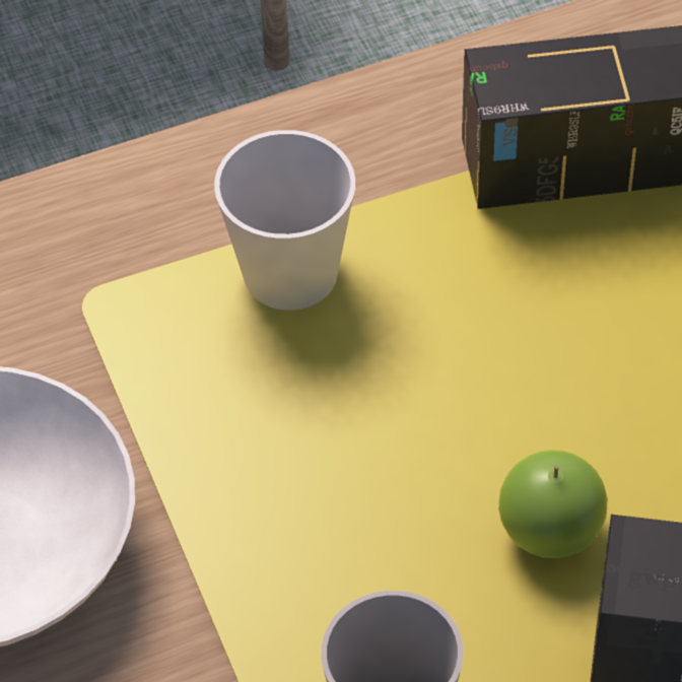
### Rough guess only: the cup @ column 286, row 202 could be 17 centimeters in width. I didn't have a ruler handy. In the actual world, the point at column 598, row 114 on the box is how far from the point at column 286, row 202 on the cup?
21 centimeters

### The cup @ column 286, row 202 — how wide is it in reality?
8 centimeters

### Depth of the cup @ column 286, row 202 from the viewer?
157 centimeters

